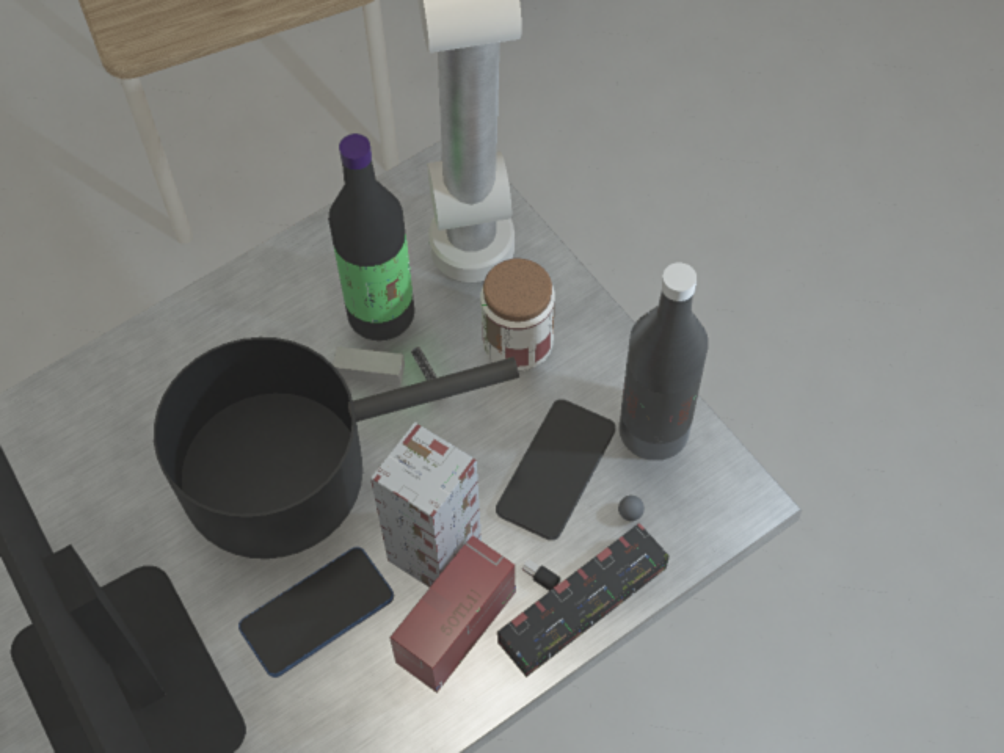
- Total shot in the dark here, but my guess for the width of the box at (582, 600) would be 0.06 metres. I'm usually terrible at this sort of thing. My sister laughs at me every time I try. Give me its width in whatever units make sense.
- 0.05 metres
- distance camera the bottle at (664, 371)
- 1.43 metres
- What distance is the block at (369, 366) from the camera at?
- 1.63 metres
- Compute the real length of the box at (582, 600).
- 0.19 metres
